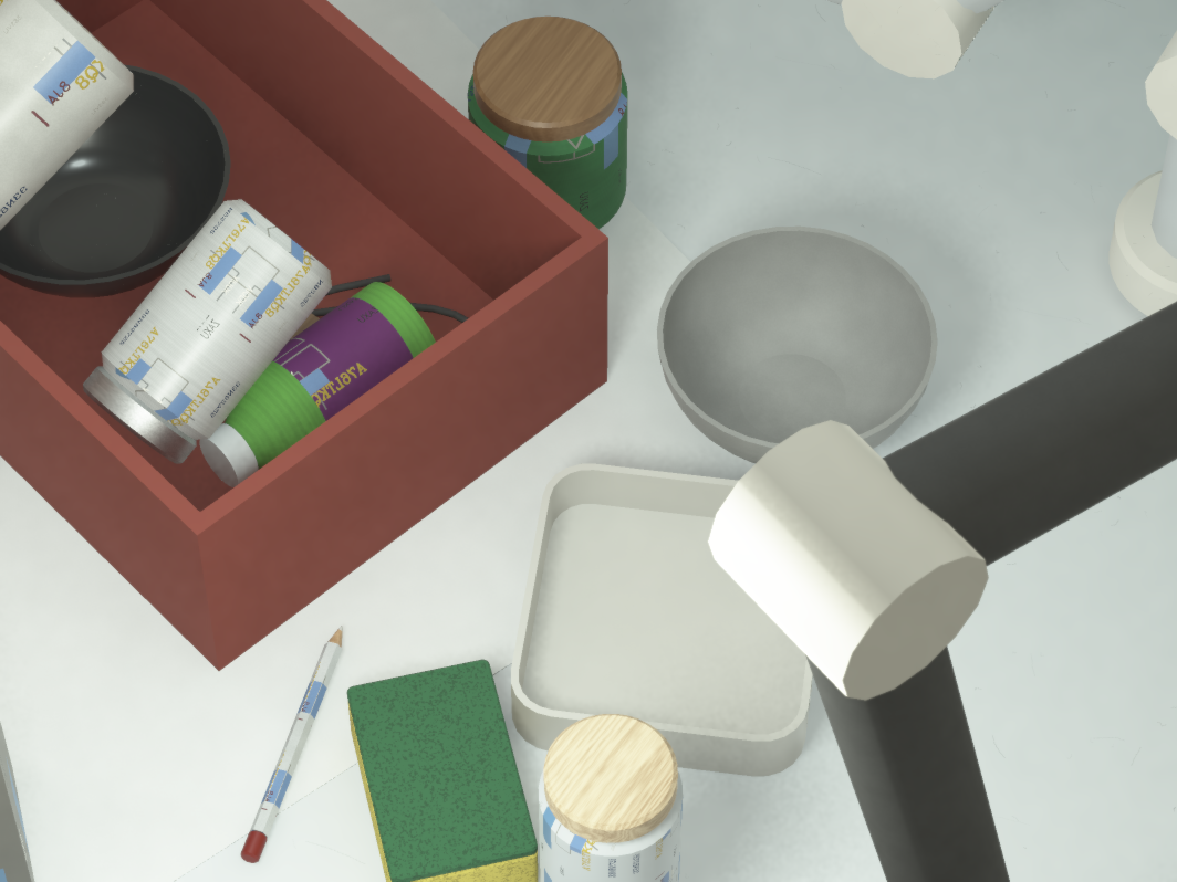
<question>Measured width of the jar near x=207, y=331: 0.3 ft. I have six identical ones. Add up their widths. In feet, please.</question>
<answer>1.8 ft</answer>
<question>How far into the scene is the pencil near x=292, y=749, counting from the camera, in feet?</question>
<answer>7.5 ft</answer>
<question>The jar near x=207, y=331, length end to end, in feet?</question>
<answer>0.5 ft</answer>
